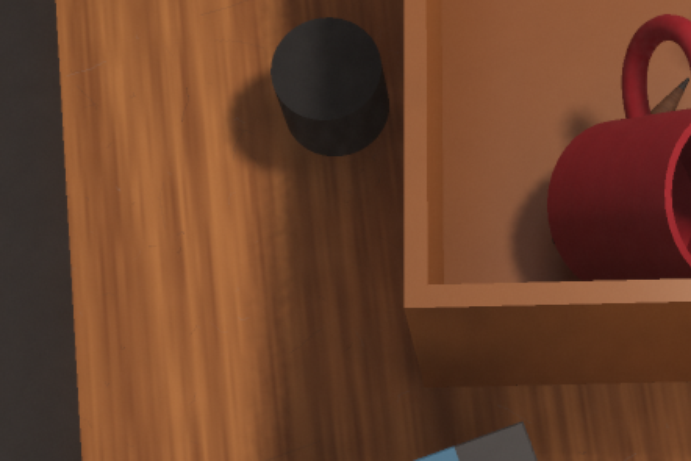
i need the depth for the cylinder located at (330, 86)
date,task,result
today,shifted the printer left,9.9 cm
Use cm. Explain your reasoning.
True span ≈ 4.2 cm
Endpoints: (281, 103), (382, 70)
Apparent span = √((382 − 281)² + (103 − 70)²) = 106 px
Focal length ≈ 1990 px
Distance = focal length × true span ÷ apparent span = 1990 × 4.2 ÷ 106 = 78.8 cm
